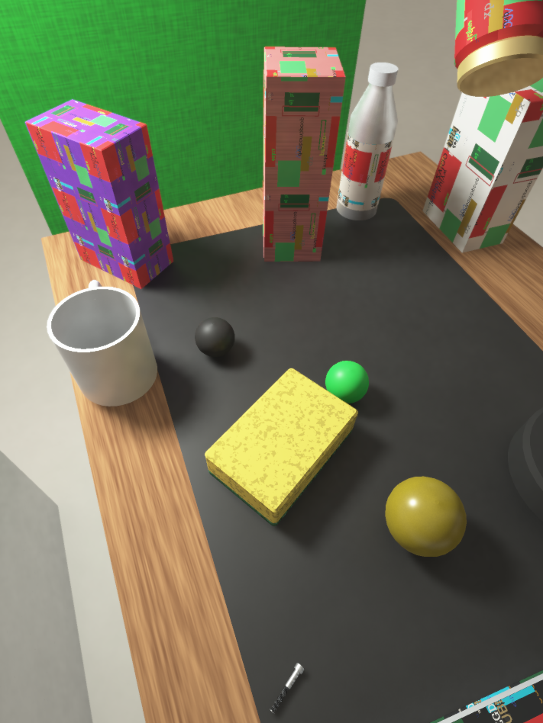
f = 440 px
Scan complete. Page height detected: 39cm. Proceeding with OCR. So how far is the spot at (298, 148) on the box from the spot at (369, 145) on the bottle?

13cm

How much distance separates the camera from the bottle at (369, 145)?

52cm

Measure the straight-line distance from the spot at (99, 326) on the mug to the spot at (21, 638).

57cm

